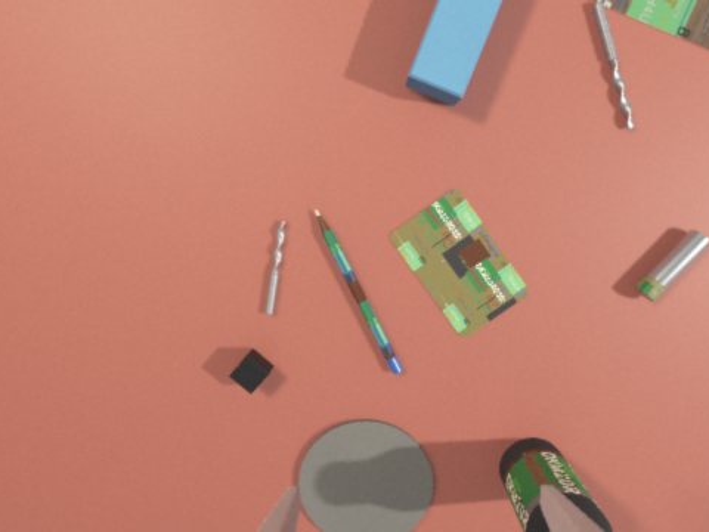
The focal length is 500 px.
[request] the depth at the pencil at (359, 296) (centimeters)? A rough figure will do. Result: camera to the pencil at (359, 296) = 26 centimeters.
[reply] 26 centimeters
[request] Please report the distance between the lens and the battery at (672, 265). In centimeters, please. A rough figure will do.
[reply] 25 centimeters
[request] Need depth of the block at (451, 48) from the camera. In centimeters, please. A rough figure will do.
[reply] 22 centimeters
